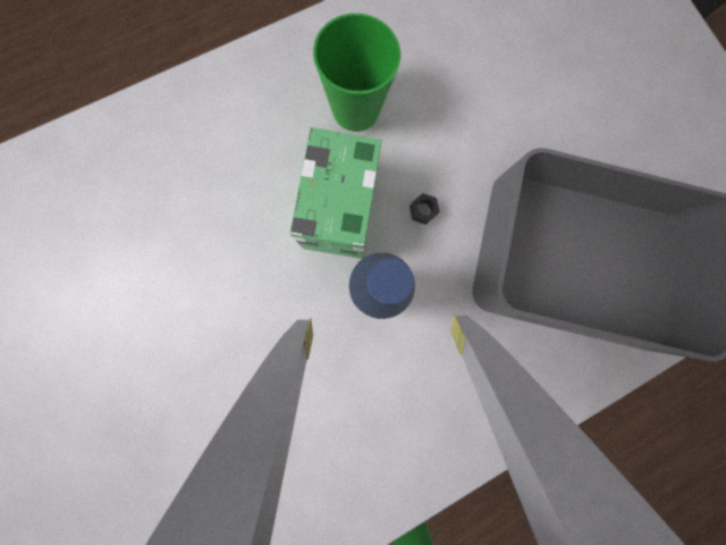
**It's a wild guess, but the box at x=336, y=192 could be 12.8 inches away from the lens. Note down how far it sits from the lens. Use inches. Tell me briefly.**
It's about 11.3 inches away.

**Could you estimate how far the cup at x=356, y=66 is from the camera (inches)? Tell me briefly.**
That's 14 inches.

